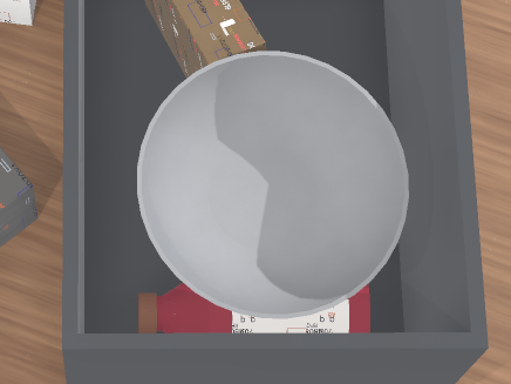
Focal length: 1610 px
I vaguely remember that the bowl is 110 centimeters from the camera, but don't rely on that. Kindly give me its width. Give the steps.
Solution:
Depth ≈ 104.9 cm
Edge pixels: (137, 184), (408, 184)
Span in the image = 408 - 137 = 271 px
Actual span = depth · span in the image / focal length = 104.9 · 271 / 1610 = 17.7 cm
